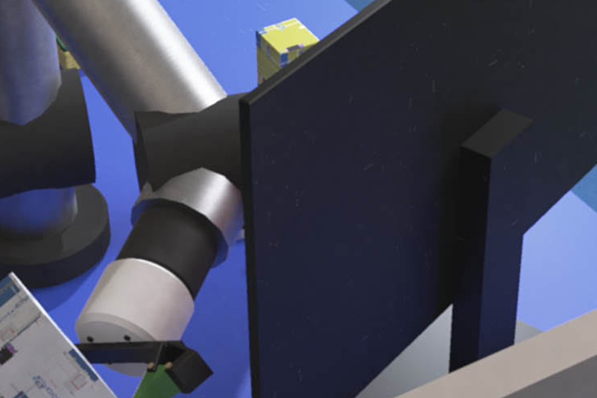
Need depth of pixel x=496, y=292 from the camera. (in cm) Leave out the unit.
127
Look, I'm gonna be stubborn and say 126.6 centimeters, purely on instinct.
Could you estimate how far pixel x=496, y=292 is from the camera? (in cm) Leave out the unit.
127
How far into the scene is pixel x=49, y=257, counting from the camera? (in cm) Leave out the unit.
147.9
